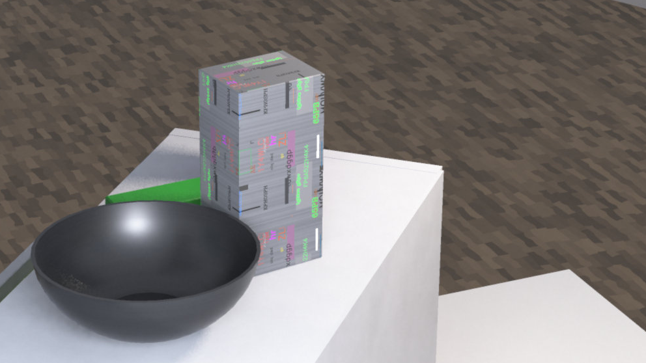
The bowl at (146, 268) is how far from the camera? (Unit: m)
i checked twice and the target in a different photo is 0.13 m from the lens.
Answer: 1.66
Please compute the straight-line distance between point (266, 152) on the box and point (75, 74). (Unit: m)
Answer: 3.44
